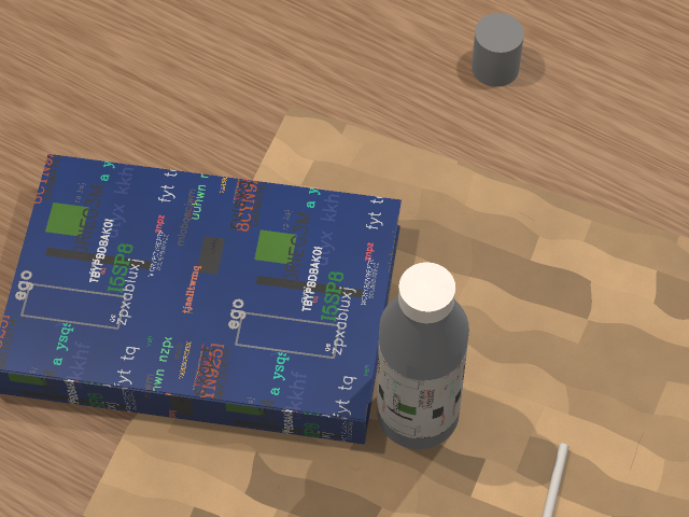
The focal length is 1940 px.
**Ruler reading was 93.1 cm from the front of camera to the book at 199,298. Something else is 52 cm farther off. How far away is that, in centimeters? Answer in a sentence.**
It works out to 145.1 cm.

